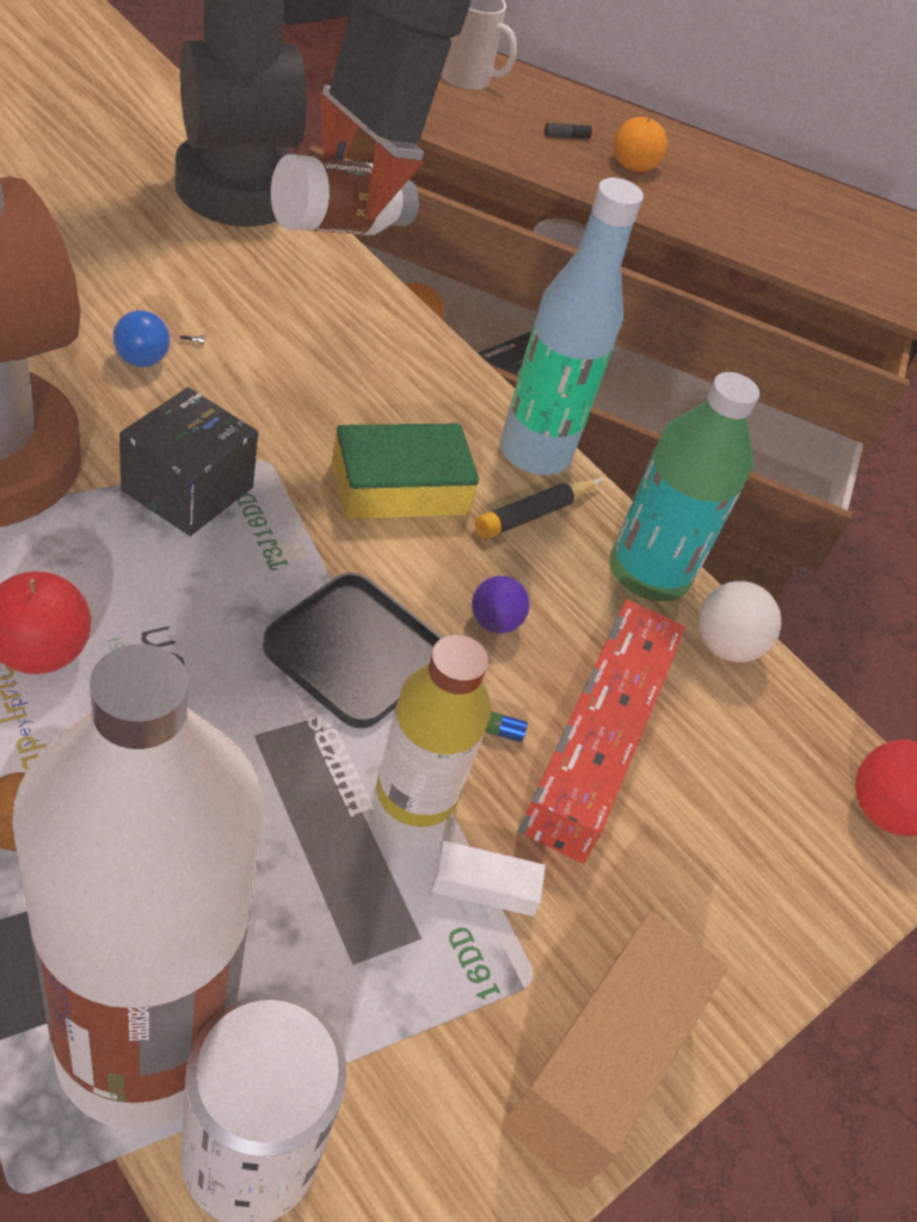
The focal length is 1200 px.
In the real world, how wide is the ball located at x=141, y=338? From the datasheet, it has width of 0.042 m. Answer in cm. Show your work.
Real span = 4.2 cm (from the question)
No estimate is needed, so the answer is 4.2 cm.
